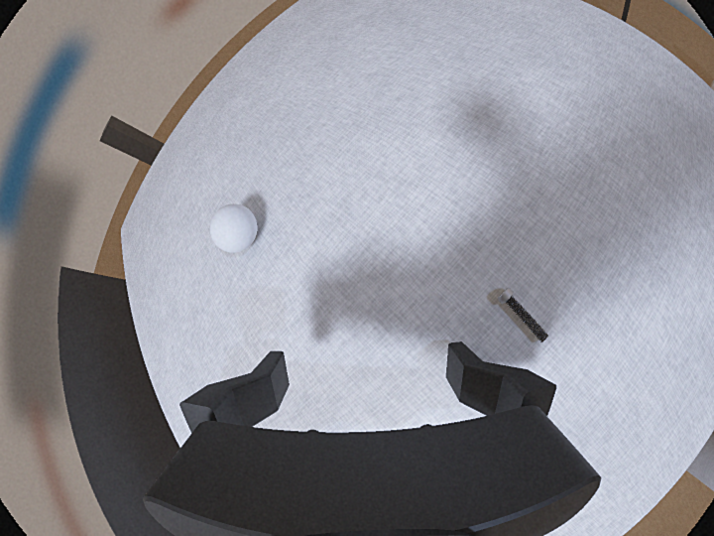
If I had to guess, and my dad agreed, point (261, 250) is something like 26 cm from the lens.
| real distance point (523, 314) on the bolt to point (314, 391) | 13.9 cm |
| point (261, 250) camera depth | 20.6 cm |
